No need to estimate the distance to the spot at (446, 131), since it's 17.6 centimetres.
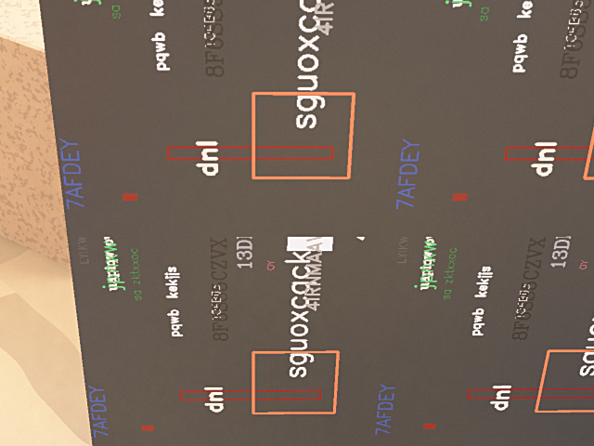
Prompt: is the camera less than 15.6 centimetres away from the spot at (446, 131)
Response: No.

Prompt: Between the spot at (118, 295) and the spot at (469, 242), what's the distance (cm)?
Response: 5.9

